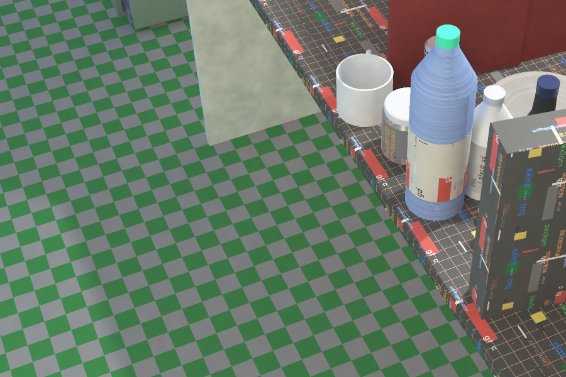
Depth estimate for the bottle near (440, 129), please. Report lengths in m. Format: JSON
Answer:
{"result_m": 1.37}
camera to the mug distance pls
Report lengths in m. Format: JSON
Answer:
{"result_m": 1.67}
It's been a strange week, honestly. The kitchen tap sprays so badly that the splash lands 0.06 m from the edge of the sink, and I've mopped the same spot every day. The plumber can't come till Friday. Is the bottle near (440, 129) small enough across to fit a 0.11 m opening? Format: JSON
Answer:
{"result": true}
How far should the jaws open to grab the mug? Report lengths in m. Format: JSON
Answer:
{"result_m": 0.09}
